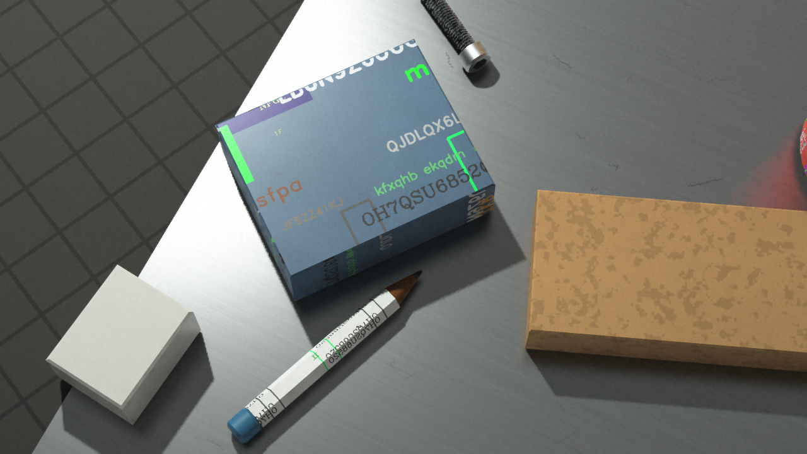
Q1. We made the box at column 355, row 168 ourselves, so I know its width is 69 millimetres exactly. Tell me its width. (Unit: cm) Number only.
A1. 6.9

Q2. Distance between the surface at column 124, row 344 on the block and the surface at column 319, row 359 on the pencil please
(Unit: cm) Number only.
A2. 5.7

